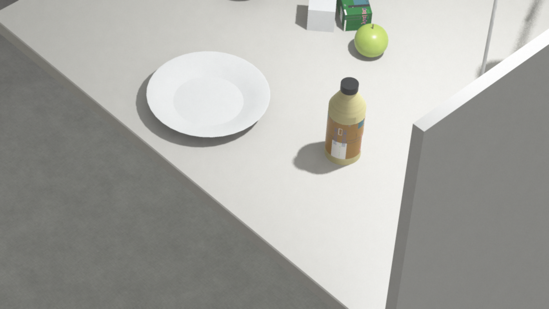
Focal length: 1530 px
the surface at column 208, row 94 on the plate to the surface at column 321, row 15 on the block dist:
0.27 meters
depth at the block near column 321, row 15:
2.79 meters
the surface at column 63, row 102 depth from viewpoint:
3.88 meters
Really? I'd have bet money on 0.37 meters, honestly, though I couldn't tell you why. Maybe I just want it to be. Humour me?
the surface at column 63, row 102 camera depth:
3.88 meters
